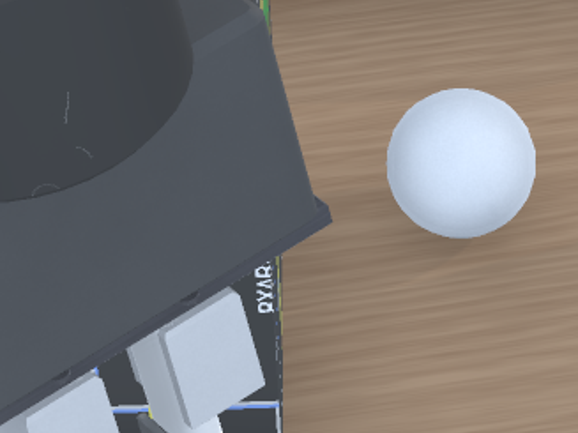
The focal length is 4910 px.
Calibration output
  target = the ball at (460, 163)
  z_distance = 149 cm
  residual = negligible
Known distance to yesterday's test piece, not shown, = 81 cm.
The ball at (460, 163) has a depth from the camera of 149 cm.
